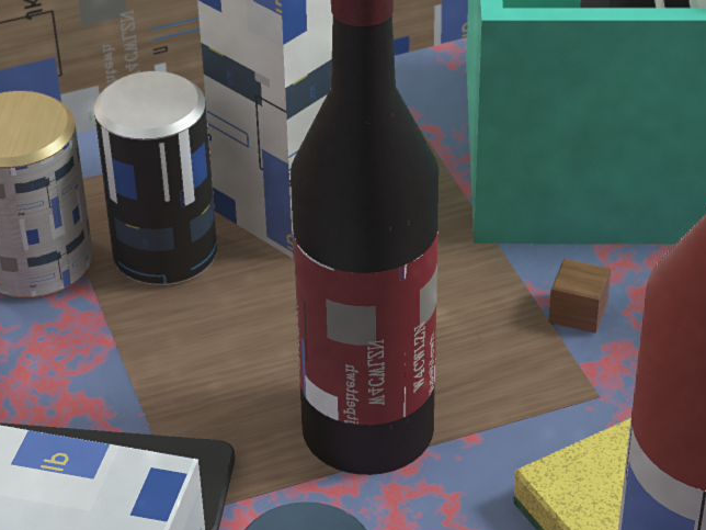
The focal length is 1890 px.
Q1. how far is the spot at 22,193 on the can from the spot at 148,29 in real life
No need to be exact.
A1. 60 cm

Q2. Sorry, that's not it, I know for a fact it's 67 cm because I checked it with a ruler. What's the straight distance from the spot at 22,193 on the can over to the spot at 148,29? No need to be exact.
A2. 67 cm

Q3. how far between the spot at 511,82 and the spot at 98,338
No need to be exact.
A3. 33 cm

